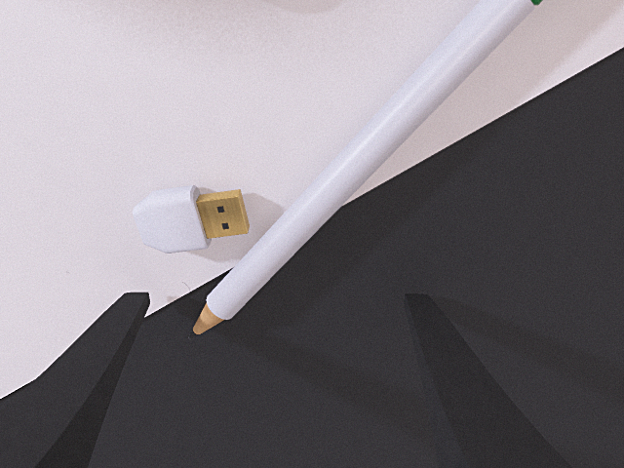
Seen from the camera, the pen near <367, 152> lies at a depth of 130 millimeters.
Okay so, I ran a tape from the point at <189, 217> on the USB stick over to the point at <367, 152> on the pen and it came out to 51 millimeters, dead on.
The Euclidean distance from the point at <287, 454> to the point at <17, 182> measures 136 millimeters.
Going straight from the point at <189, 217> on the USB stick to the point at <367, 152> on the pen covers 51 millimeters.
